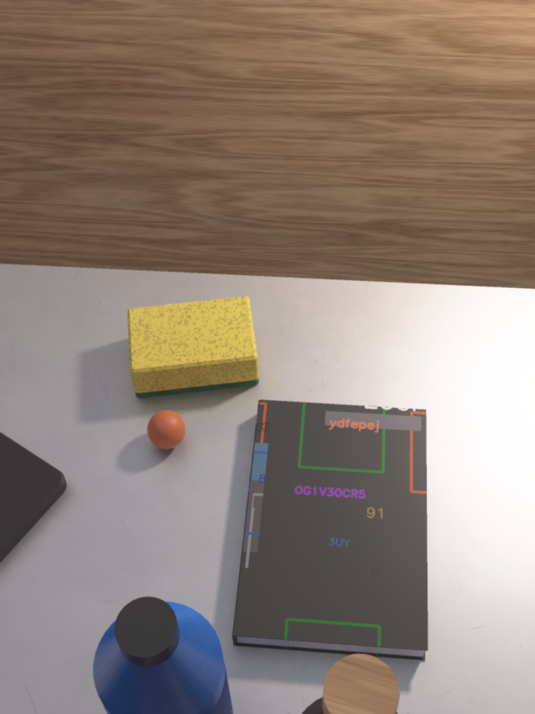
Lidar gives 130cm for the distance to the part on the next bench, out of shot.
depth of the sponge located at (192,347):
73.6cm
